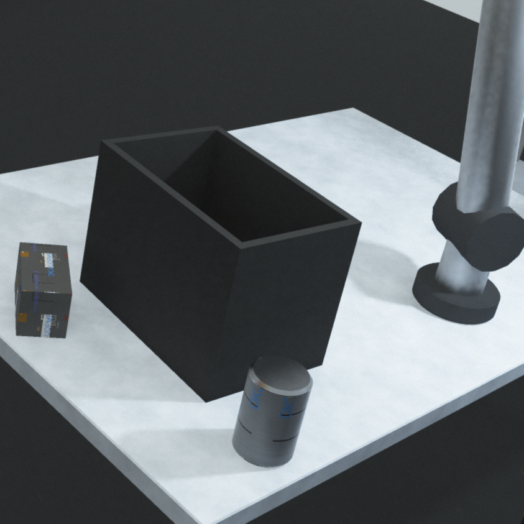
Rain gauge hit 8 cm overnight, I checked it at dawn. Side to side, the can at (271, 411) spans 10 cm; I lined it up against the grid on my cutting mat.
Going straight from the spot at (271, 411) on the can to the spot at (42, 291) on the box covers 47 cm.
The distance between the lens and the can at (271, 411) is 166 cm.
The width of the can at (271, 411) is 10 cm.
